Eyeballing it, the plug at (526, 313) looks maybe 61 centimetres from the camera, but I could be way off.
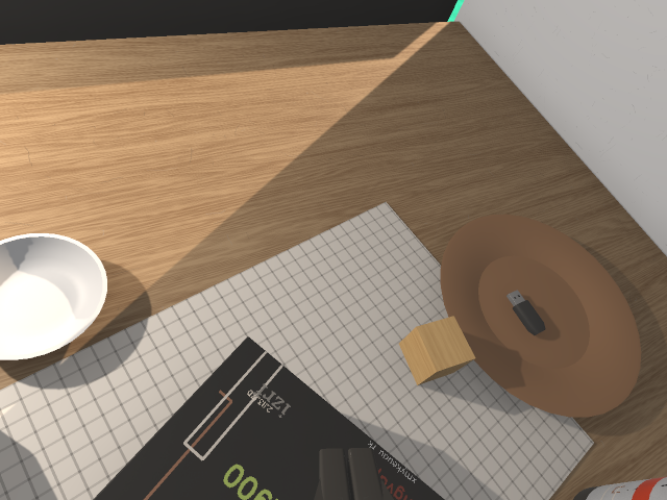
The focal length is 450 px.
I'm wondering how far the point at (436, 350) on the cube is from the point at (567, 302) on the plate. Looks like 18.2 centimetres.
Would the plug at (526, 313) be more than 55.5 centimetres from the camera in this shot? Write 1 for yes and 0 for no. 0
